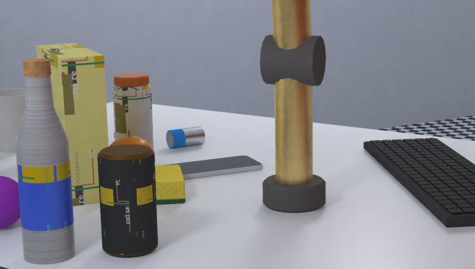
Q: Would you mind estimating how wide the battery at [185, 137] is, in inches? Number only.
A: 1.2
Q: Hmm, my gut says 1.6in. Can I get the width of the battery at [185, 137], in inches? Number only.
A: 1.2
